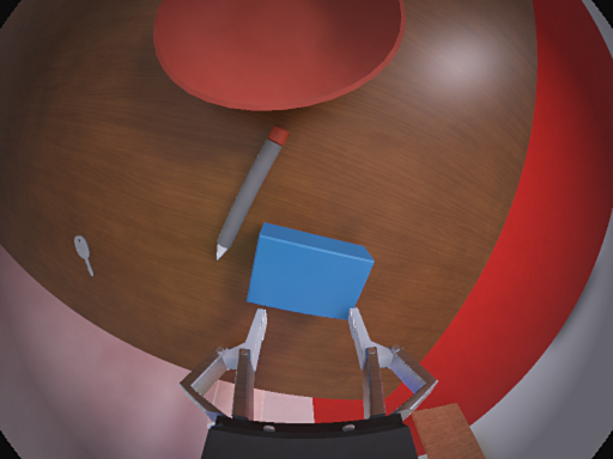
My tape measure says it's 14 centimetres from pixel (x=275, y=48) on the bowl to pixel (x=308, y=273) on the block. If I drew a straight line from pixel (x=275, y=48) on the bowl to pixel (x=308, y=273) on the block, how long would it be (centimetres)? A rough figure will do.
It's 14 centimetres.
